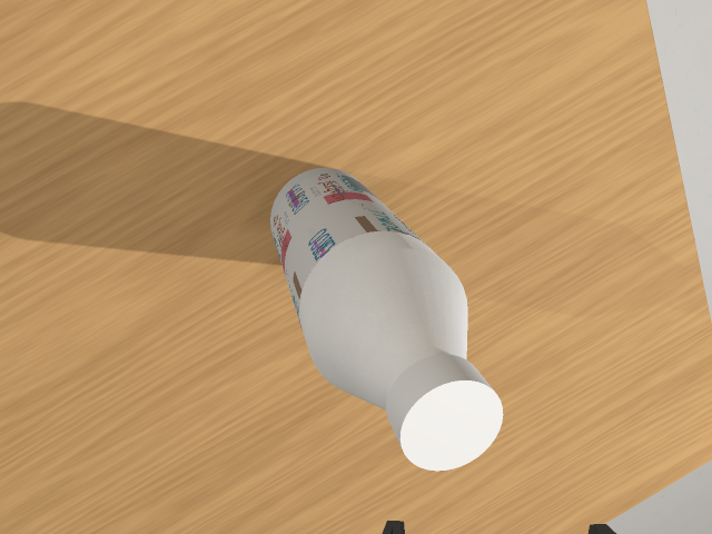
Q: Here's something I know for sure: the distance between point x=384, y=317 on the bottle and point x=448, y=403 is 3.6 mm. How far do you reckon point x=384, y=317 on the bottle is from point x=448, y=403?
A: It looks closer to 3.6 cm, so I'd double-check that 3.6 mm.
